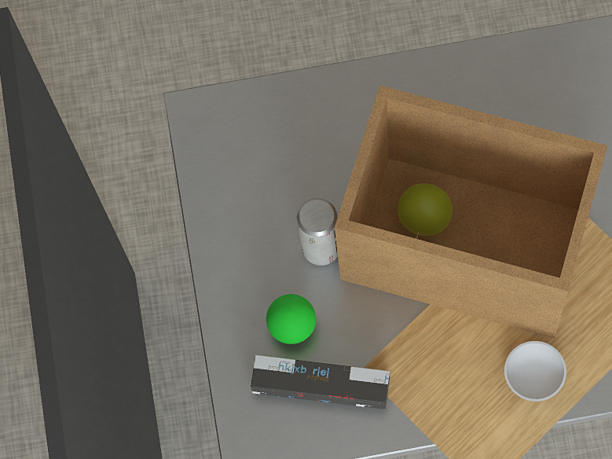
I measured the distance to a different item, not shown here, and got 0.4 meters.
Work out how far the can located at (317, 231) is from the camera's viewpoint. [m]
2.4 meters.
